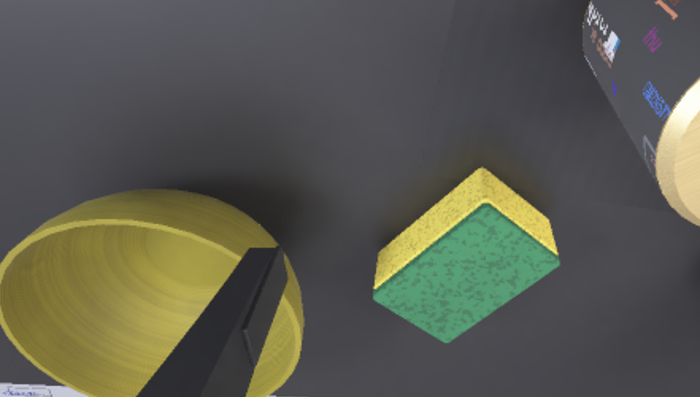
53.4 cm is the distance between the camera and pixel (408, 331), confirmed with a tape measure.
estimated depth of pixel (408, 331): 53.4 cm.
